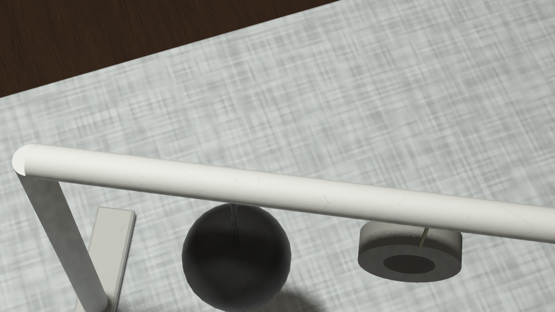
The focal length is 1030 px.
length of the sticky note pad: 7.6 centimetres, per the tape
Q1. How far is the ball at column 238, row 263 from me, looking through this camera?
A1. 63.4 centimetres

